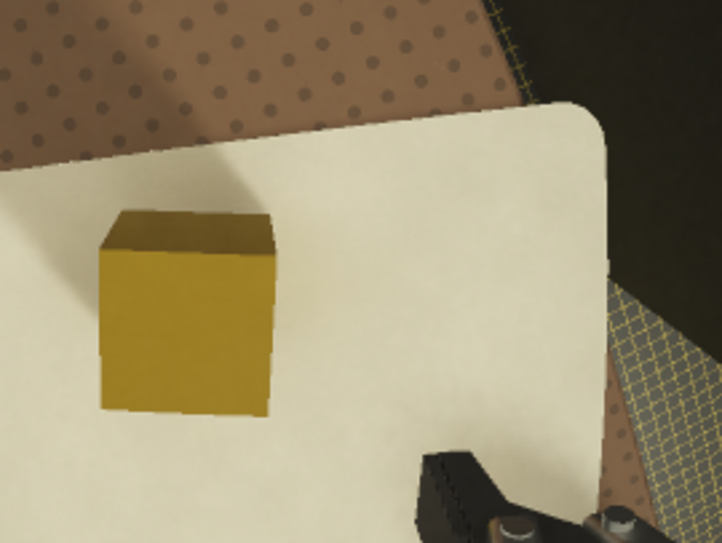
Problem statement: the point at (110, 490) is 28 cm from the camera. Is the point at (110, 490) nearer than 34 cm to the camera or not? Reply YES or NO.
YES
